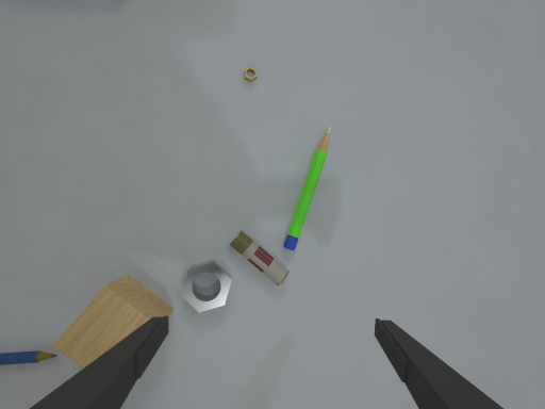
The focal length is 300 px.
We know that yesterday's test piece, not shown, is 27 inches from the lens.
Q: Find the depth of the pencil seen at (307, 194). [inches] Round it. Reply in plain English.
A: Estimated at 9 inches.
